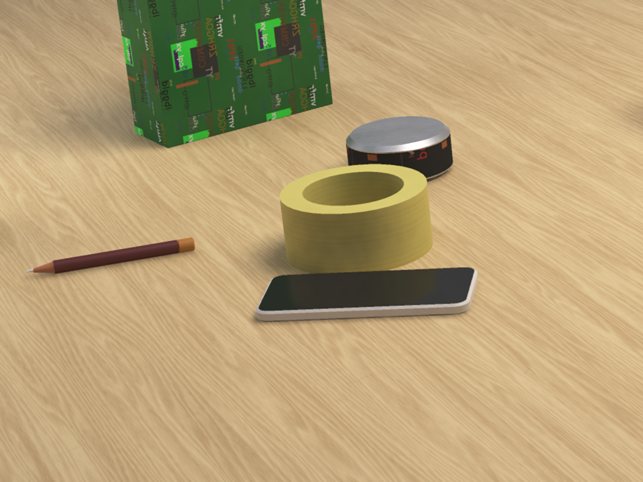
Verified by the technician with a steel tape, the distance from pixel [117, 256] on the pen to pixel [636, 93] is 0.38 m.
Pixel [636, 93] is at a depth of 1.51 m.
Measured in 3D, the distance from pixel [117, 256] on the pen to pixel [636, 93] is 0.38 m.
